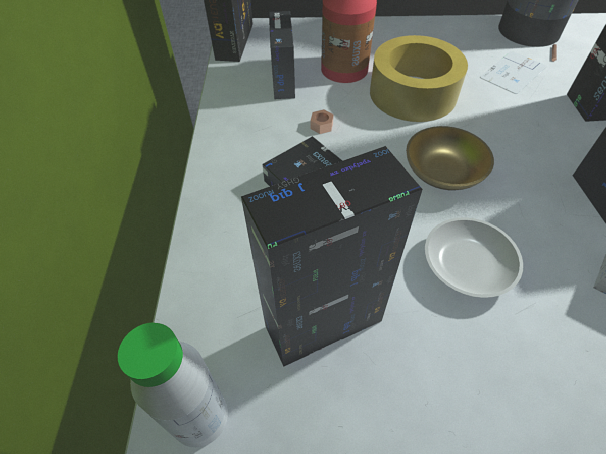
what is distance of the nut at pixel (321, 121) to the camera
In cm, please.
roughly 51.5 centimeters
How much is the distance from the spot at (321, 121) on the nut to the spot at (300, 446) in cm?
roughly 34.5 centimeters
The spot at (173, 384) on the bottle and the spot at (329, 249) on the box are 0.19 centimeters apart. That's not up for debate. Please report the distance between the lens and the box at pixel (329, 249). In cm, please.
roughly 24.6 centimeters
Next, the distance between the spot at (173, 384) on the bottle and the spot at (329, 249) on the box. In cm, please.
Roughly 11.1 centimeters. The 0.19 centimeters figure must have the wrong number or unit.
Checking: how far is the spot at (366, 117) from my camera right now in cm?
roughly 54 centimeters
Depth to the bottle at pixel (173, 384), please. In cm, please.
roughly 23.6 centimeters
